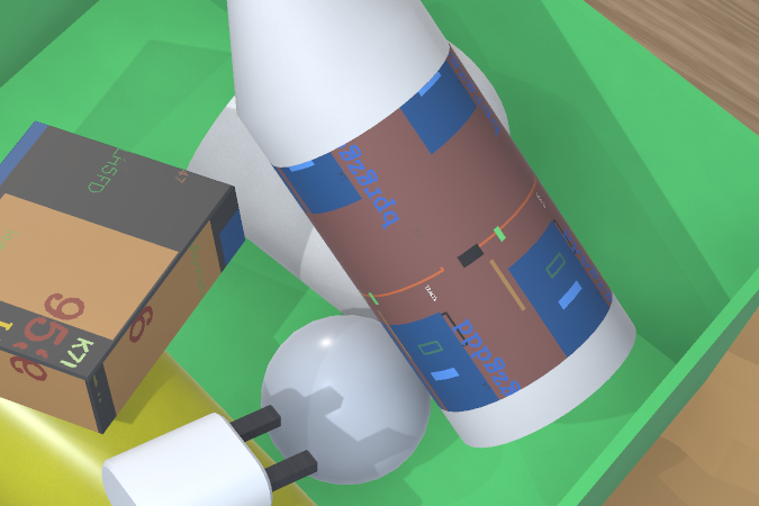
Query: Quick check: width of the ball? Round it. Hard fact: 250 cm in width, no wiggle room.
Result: 250 cm can't be right. It looks like about 5 cm.
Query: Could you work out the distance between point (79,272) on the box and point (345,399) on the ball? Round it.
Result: Roughly 12 cm.
